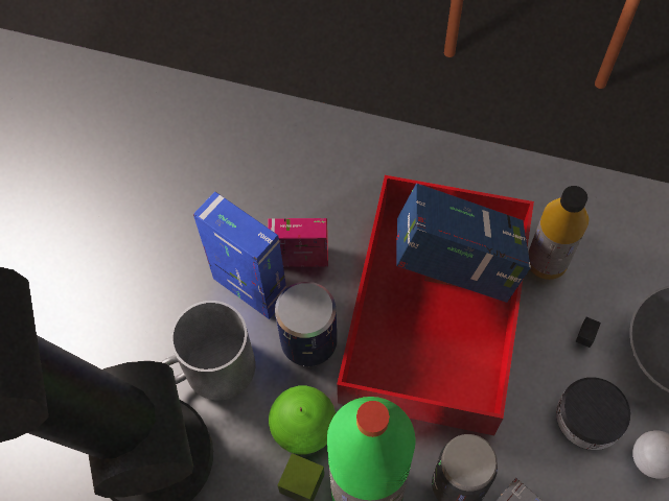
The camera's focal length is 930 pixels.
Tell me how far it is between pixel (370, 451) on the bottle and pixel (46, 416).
29.7 centimeters
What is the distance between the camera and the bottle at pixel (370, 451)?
87.6 centimeters
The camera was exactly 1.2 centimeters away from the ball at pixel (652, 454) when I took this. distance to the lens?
It looks closer to 109.1 centimeters, so I'd double-check that 1.2 centimeters.
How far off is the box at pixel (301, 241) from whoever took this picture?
119.9 centimeters
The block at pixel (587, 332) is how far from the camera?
119.2 centimeters
